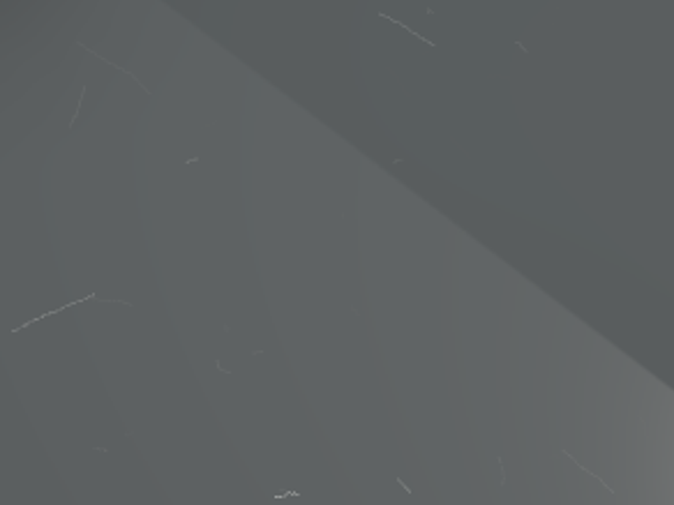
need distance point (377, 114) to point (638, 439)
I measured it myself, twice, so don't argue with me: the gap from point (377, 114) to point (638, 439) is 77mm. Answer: 77mm
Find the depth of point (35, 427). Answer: approximately 173mm
